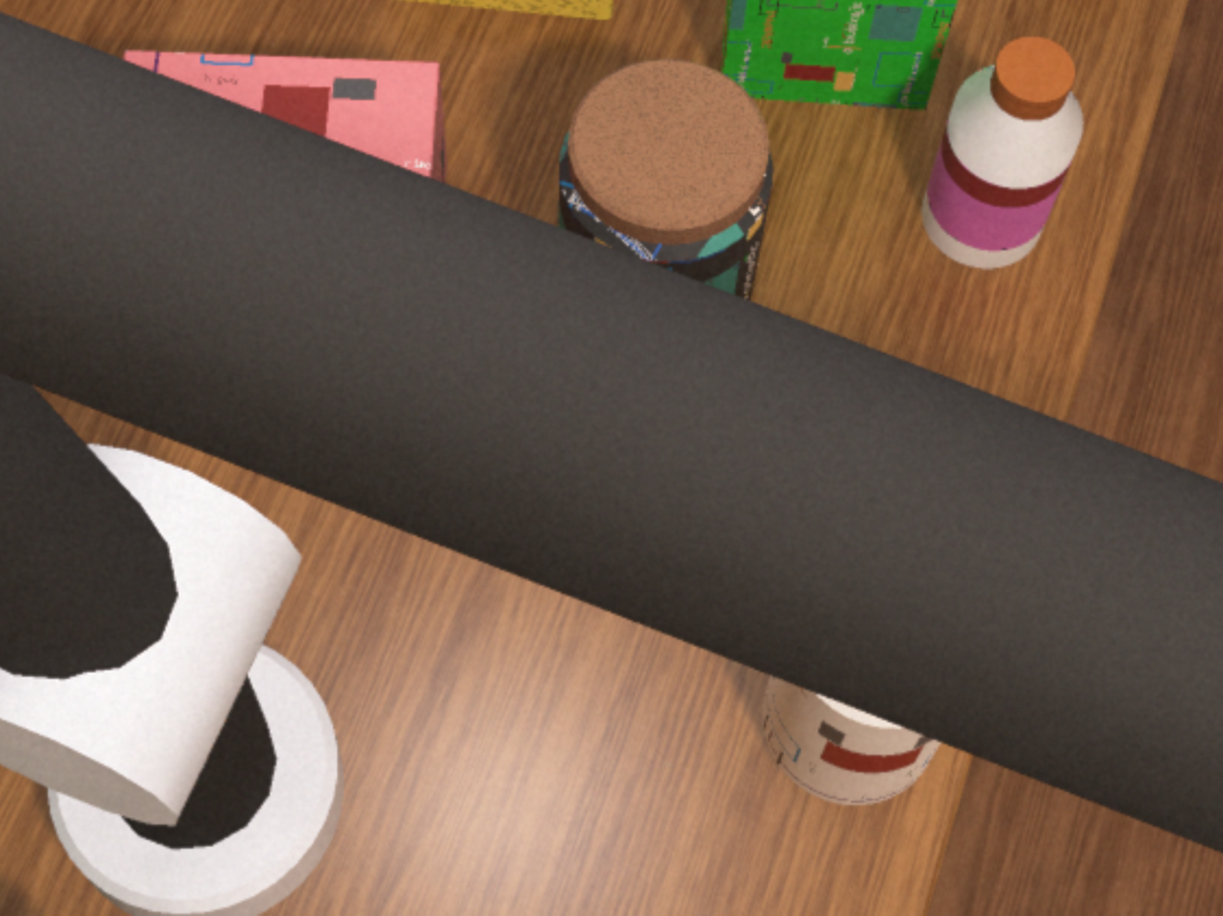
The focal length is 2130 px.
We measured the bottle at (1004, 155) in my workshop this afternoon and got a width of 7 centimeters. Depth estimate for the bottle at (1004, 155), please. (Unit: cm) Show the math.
Real size = 7.0 cm (your figure)
Opposite edges: (946, 131), (1066, 171)
Size in the image = sqrt((1066 - 946)^2 + (171 - 131)^2) = 126 px
Distance from the camera = focal length * real size / size in the image = 2130 * 7.0 / 126 = 118.3 cm
